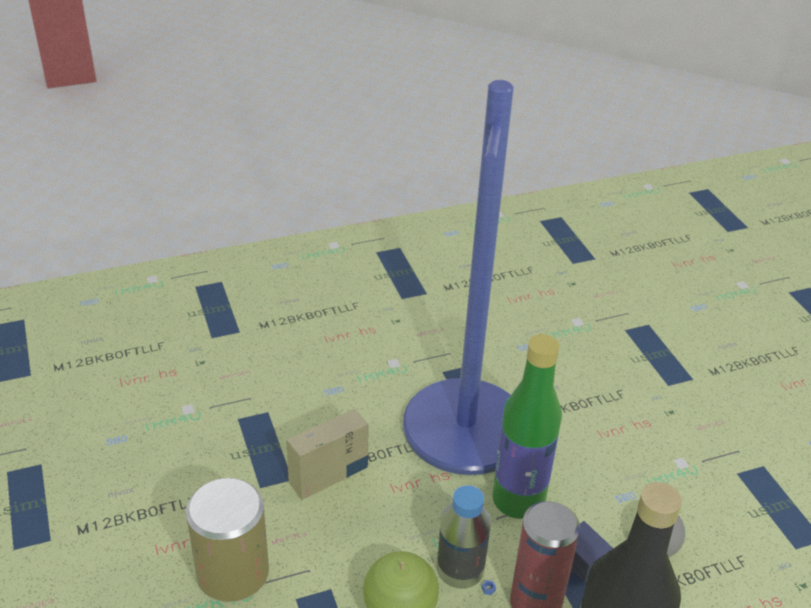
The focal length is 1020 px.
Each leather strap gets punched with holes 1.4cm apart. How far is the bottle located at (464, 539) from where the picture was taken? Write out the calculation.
Real size ~ 4.9 cm
Opposite edges: (439, 534), (488, 539)
Apparent size = sqrt((488 - 439)**2 + (539 - 534)**2) = 49 px
Depth = focal length * real size / apparent size = 1020 * 4.9 / 49 = 102.0 cm
